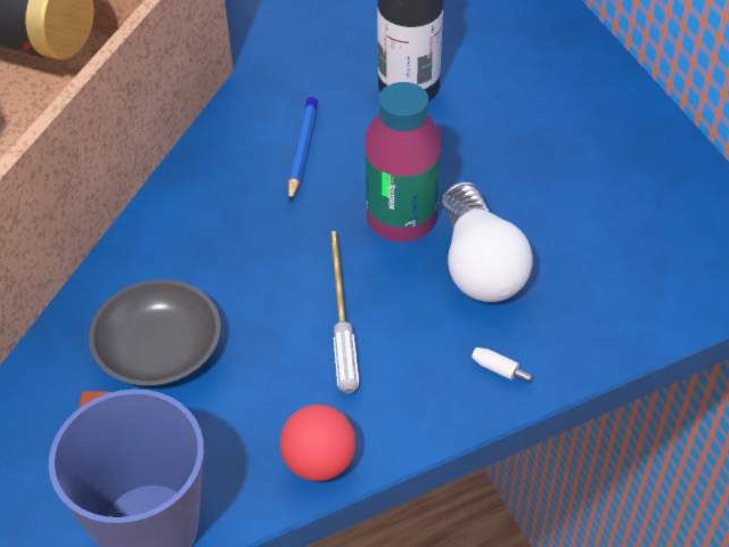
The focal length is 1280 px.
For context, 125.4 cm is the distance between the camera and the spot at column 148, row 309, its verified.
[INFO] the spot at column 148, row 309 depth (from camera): 125.4 cm
